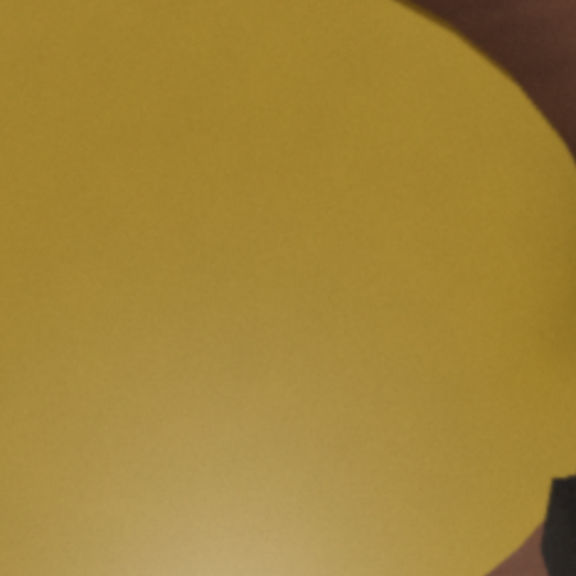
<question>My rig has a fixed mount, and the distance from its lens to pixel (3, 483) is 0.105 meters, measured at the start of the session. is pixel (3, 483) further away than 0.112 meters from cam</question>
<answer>no</answer>
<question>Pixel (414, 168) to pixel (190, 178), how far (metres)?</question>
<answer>0.02</answer>
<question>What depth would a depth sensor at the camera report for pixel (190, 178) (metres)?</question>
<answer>0.087</answer>
